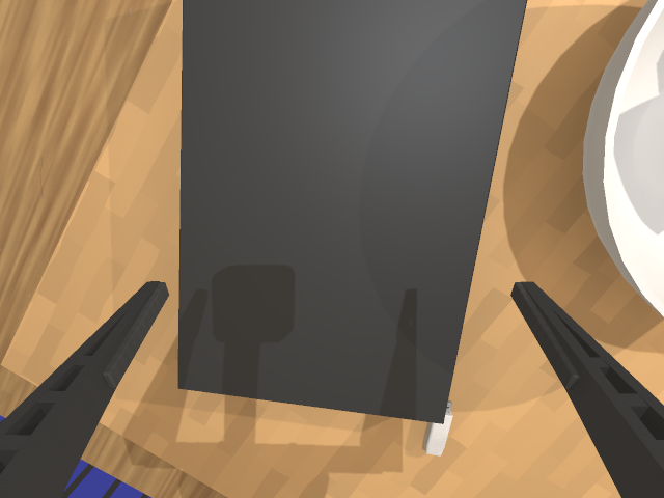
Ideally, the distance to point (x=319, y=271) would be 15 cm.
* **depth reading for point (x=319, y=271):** 20 cm
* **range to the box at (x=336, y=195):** 19 cm
